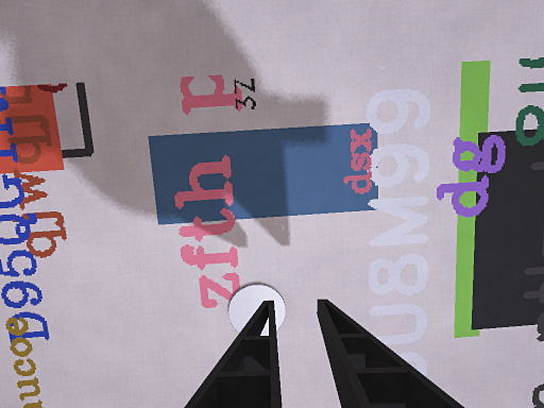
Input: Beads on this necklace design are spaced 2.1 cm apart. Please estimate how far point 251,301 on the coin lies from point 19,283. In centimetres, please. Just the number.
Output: 10
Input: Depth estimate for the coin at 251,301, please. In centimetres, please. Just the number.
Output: 17.4
